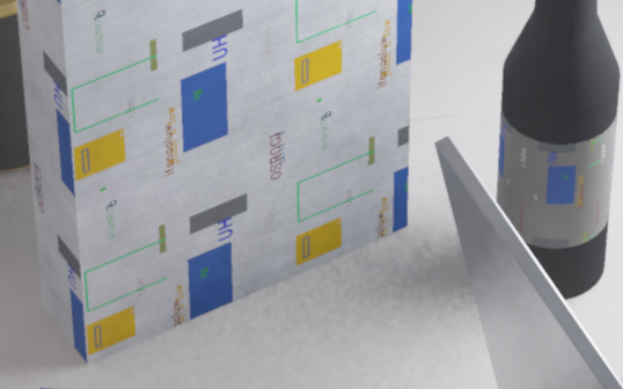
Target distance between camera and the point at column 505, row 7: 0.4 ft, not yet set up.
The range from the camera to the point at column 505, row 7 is 6.3 ft.
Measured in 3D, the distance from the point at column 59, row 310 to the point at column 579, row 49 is 1 ft.
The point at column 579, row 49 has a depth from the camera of 5.4 ft.
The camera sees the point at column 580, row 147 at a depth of 5.5 ft.
